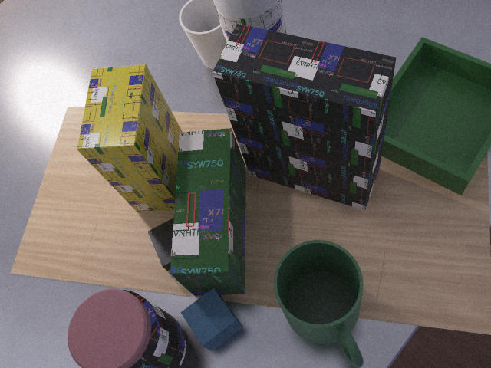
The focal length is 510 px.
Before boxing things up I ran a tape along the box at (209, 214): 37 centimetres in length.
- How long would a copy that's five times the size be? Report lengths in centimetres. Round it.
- 185 centimetres.
